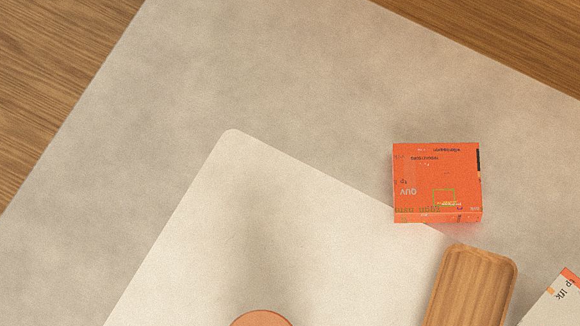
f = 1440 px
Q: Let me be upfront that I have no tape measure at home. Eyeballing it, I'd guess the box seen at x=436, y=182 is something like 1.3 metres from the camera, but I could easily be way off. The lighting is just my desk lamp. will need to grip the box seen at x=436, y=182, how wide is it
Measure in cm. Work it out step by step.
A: Distance from the camera ≈ 141.3 cm
Endpoints: (393, 183), (480, 181)
Span in pixels = √((480 − 393)² + (183 − 181)²) = 87 px
Actual span = distance from the camera × span in pixels ÷ focal length = 141.3 × 87 ÷ 1440 = 8.5 cm
